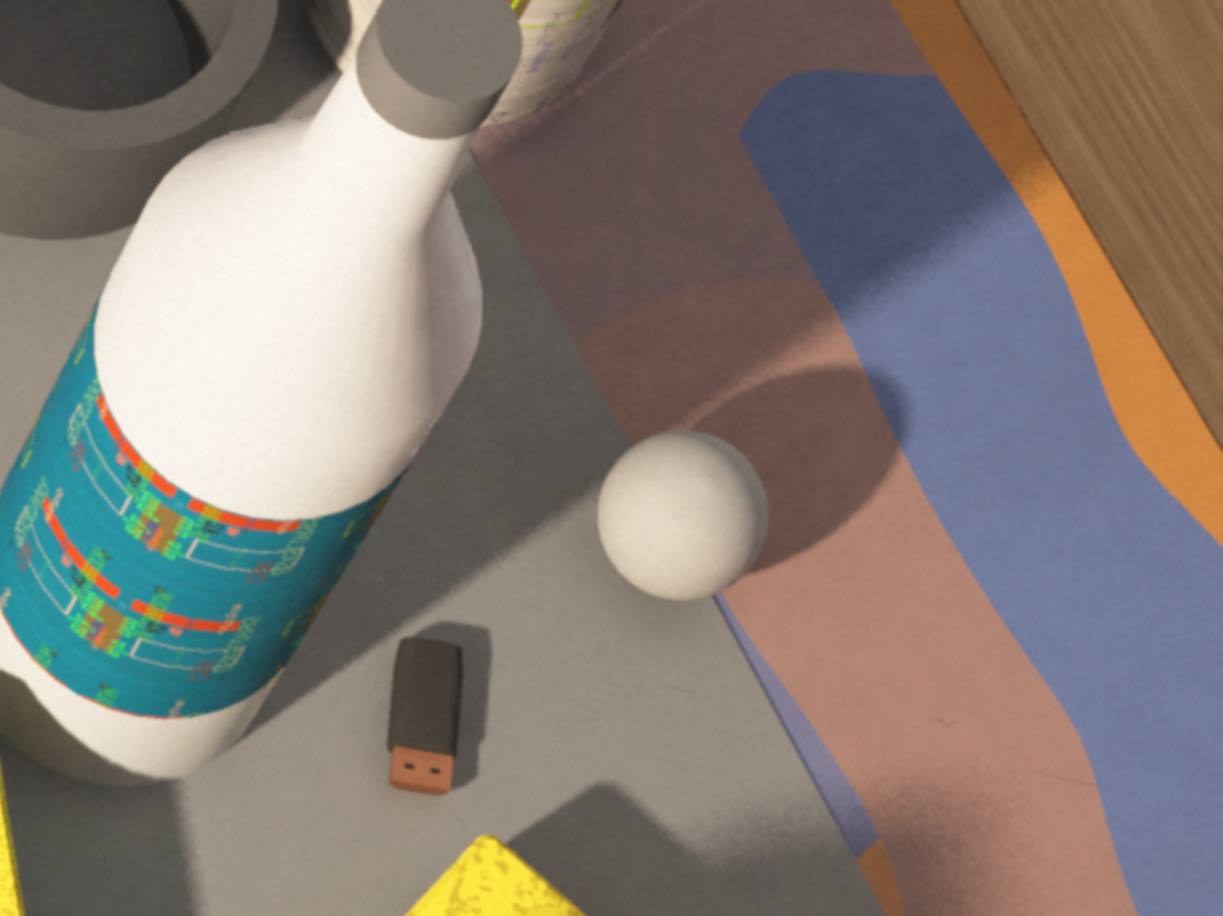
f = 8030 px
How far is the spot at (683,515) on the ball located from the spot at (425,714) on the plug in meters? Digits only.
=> 0.08
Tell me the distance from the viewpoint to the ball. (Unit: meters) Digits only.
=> 1.86
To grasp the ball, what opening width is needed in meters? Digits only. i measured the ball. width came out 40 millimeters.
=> 0.04
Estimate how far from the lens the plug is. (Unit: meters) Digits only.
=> 1.89
